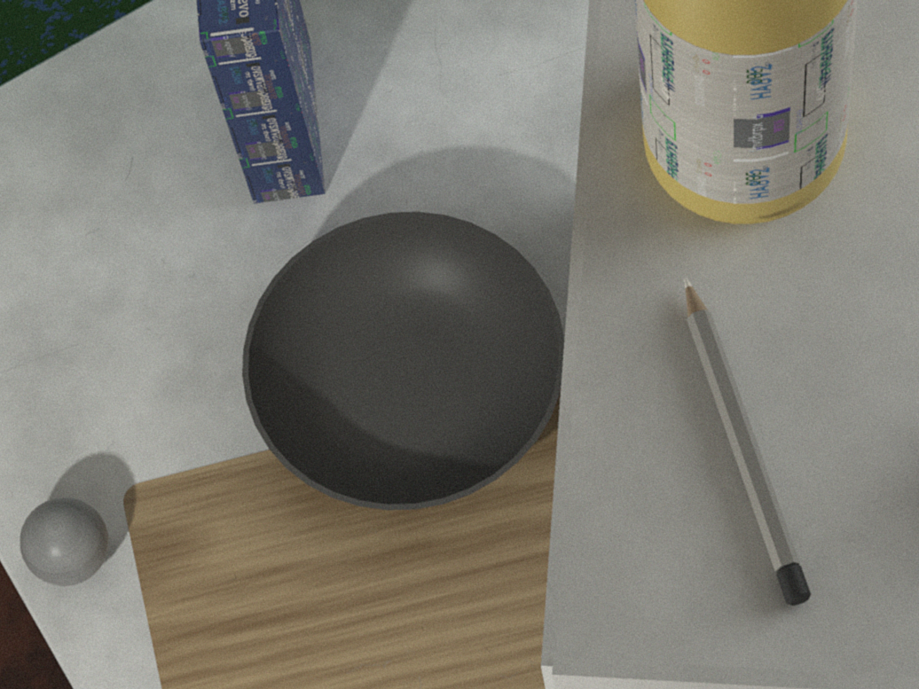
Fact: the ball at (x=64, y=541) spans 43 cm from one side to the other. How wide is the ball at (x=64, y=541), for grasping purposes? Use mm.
I think there's been a mix-up: it looks like 43 mm, not 43 cm.
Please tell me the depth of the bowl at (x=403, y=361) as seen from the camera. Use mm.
1516 mm
